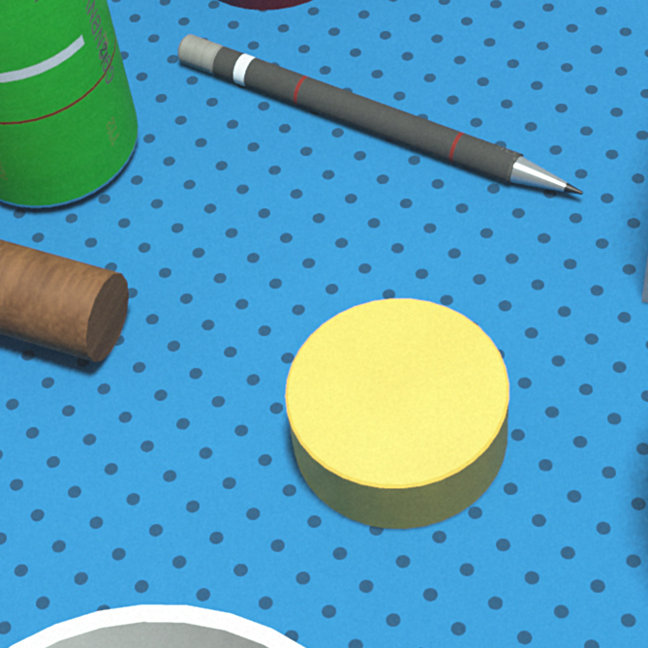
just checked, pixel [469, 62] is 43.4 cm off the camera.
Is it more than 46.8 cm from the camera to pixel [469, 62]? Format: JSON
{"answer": false}

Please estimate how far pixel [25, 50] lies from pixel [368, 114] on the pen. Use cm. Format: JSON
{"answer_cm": 9.1}

